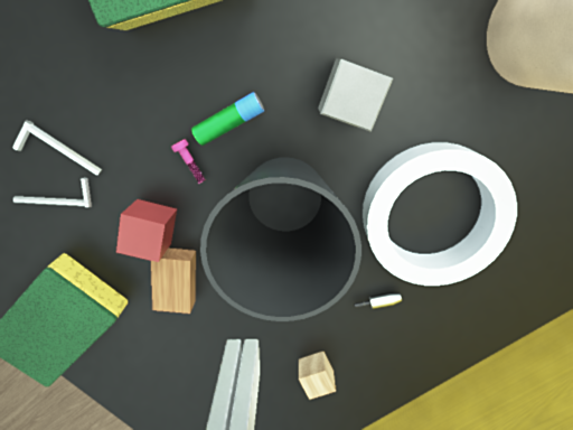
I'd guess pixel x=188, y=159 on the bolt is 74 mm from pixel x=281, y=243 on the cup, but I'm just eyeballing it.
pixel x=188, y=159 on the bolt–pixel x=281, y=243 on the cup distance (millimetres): 90
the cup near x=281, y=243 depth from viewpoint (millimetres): 293
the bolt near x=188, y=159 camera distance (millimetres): 284
